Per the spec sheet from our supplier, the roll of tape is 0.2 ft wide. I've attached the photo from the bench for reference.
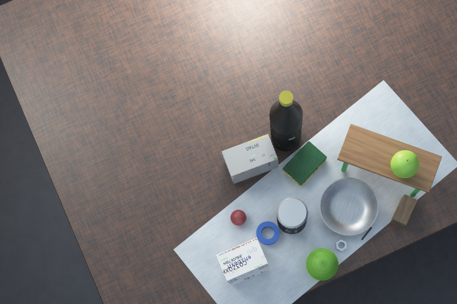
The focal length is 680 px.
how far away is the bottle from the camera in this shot 5.4 ft
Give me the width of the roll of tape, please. 0.2 ft
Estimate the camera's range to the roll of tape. 6 ft
